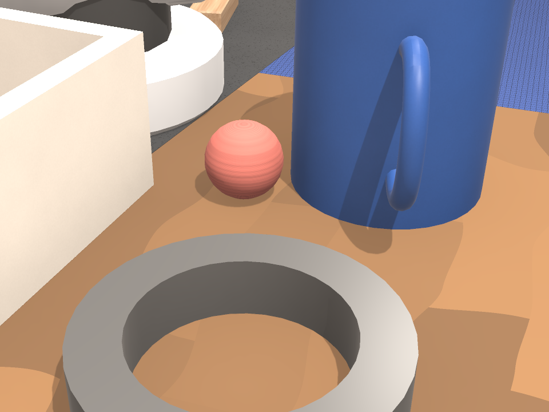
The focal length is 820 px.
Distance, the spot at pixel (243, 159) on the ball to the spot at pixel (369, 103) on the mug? 6.1 centimetres
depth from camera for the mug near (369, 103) 33 centimetres
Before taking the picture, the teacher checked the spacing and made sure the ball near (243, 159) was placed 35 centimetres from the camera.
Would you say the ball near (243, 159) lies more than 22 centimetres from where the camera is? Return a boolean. true
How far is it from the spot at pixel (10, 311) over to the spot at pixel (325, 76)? 15.2 centimetres
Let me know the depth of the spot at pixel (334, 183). 35.2 centimetres
